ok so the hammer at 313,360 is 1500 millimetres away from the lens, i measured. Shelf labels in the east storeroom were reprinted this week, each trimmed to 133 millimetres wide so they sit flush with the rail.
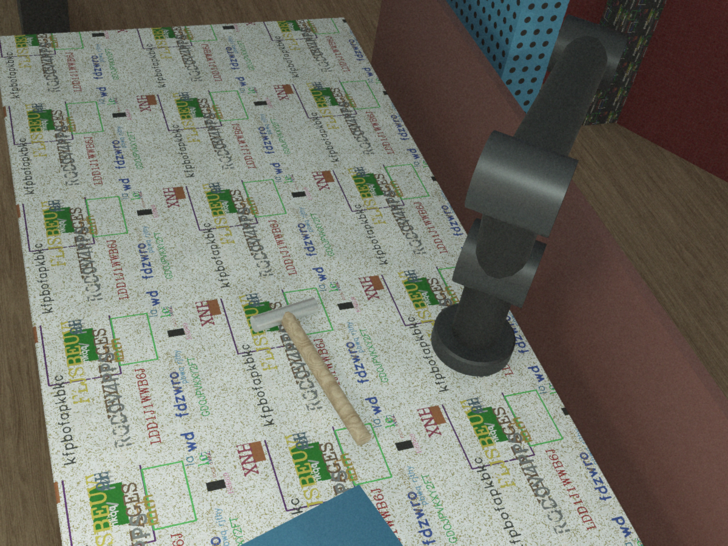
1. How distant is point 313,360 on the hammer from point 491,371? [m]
Roughly 0.29 meters
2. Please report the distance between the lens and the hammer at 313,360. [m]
1.5 meters
